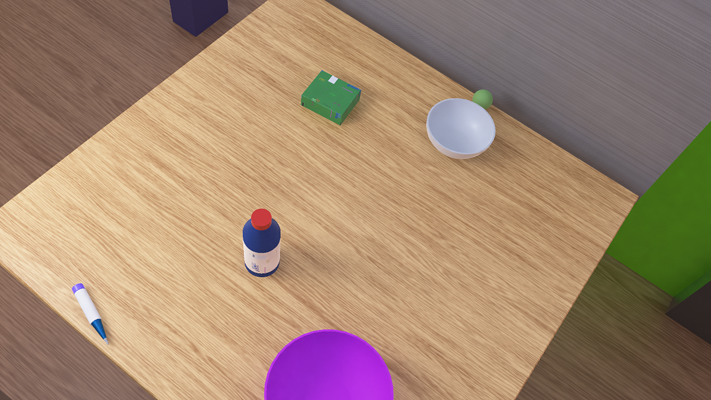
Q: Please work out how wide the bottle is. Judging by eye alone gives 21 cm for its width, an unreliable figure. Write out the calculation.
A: Distance ≈ 101.6 cm
Endpoints: (243, 242), (280, 242)
Size in pixels = 280 - 243 = 37 px
Focal length ≈ 670 px
Physical size = distance · size in pixels / focal length = 101.6 · 37 / 670 = 5.6 cm
